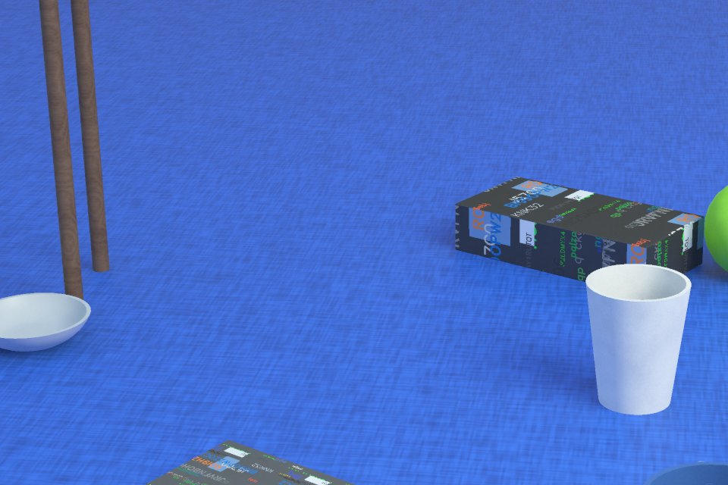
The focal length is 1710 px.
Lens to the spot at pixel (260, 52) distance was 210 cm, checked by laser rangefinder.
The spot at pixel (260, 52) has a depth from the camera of 210 cm.
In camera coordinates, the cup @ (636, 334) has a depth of 109.2 cm.
